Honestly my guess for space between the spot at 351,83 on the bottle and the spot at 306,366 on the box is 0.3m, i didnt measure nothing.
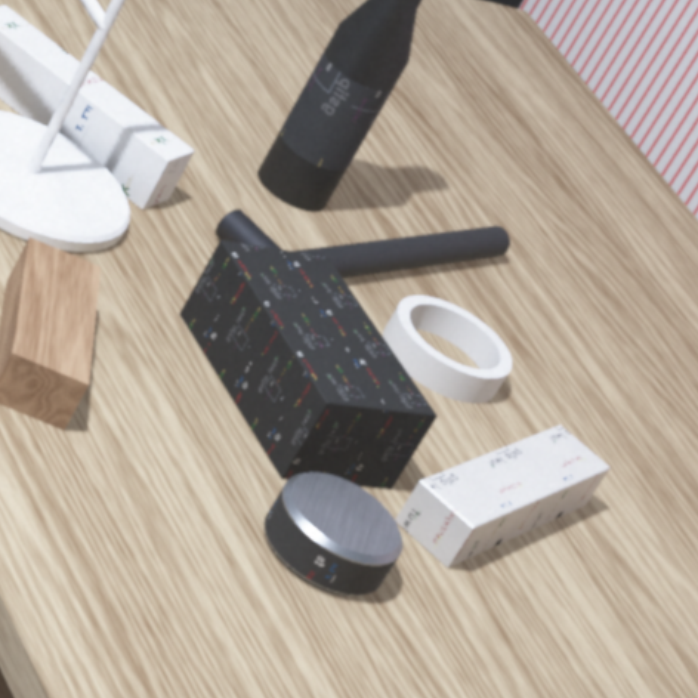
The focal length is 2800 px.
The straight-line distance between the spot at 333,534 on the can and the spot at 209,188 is 0.46m.
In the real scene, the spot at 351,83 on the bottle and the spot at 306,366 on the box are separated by 0.35m, point to point.
